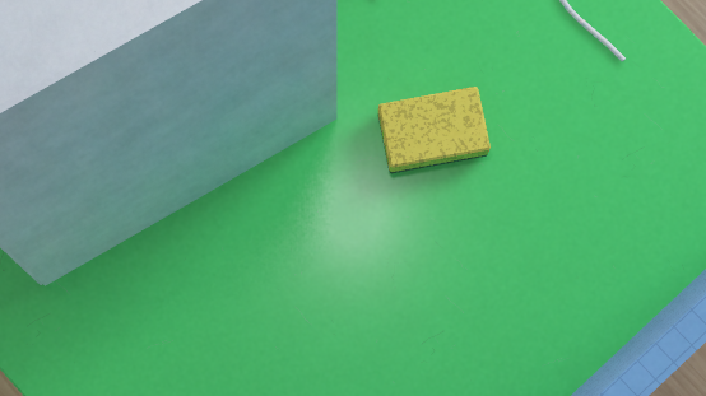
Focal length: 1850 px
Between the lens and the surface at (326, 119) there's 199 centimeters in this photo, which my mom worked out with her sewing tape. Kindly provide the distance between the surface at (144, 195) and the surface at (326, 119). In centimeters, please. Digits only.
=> 24.1
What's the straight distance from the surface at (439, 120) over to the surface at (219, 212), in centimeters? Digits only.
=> 25.5
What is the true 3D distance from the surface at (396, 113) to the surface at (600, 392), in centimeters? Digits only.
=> 76
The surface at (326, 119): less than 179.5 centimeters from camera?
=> No
